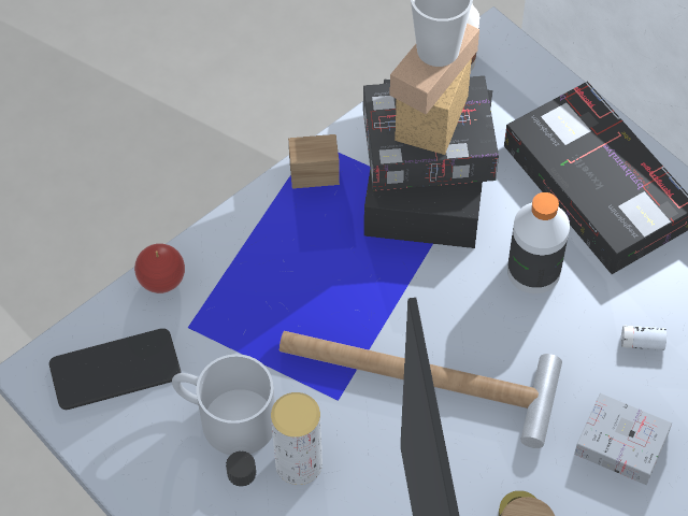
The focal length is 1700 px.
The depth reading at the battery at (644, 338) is 2 m.
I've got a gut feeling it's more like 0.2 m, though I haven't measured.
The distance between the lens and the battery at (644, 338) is 2 m.
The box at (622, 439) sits 1.9 m from the camera.
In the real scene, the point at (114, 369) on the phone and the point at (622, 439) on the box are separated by 0.6 m, point to point.
